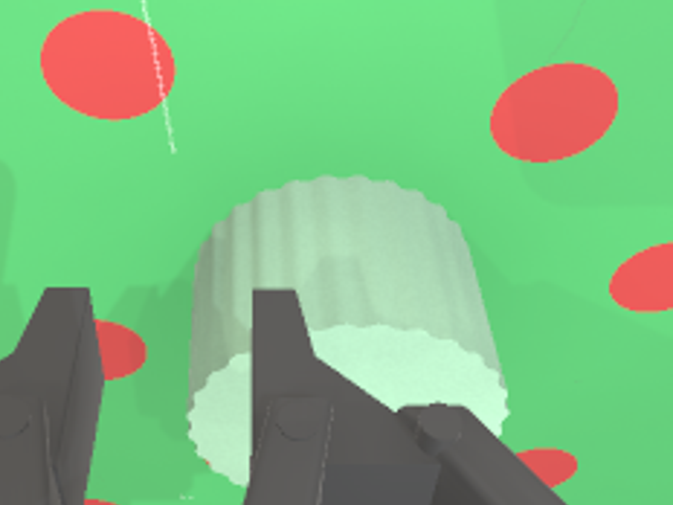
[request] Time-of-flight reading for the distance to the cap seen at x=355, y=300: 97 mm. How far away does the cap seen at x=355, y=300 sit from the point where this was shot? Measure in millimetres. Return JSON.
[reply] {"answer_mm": 97}
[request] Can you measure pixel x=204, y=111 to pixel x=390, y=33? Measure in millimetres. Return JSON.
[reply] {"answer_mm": 23}
